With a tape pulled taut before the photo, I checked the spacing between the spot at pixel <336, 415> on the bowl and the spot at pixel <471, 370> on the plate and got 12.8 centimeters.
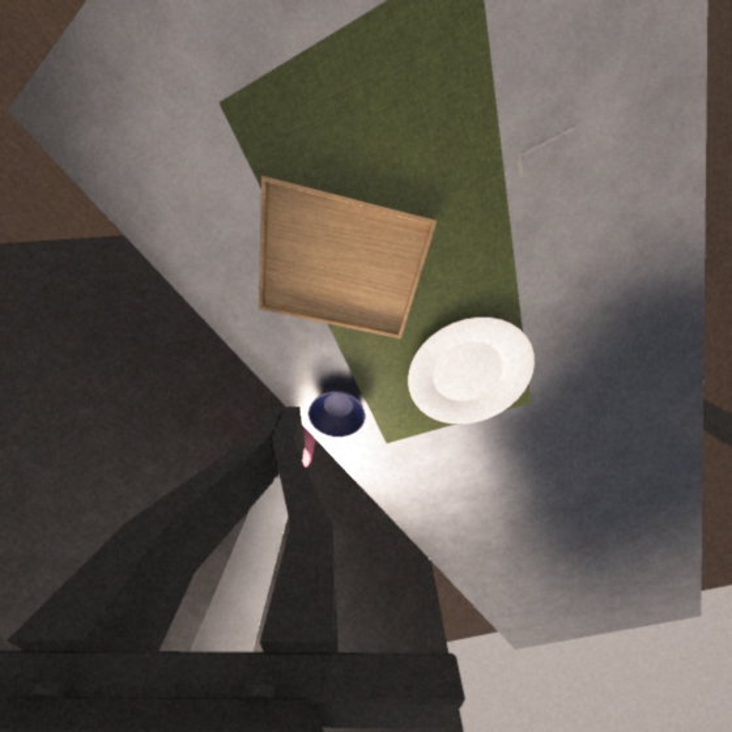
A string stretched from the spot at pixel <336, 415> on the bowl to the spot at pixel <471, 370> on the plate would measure 12.8 centimeters.
